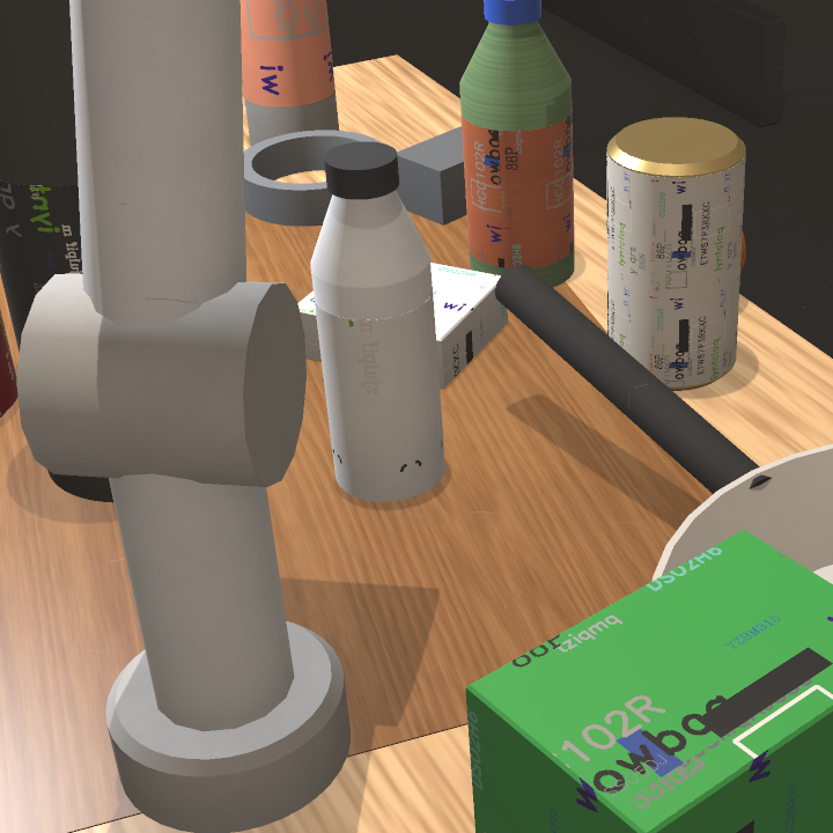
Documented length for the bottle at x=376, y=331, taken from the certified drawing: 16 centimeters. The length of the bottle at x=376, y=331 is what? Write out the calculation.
True size = 16.0 cm (as stated)
There's nothing to calculate: the length is 16.0 cm.
